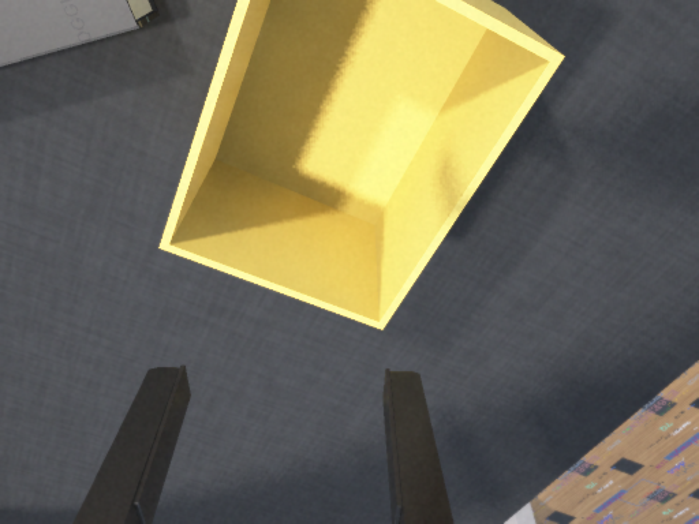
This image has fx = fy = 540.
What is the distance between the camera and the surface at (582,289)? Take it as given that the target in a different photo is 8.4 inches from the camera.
11.9 inches

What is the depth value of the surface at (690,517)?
68.9 inches

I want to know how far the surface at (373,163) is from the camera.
10.2 inches

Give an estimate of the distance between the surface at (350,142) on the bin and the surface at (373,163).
0.6 inches

